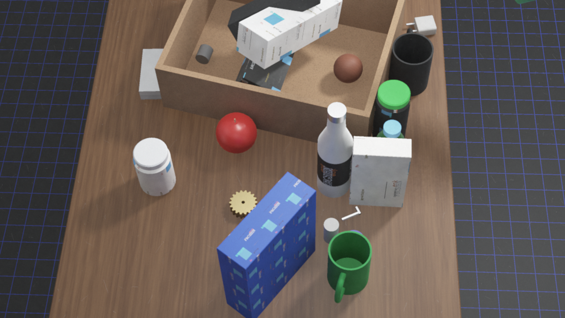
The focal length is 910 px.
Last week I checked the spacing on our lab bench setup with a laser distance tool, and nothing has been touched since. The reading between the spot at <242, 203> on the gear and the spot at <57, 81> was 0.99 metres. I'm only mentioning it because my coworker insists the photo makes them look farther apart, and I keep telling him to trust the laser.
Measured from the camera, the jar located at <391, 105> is 1.19 metres away.
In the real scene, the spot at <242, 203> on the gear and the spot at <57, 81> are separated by 0.99 metres, point to point.
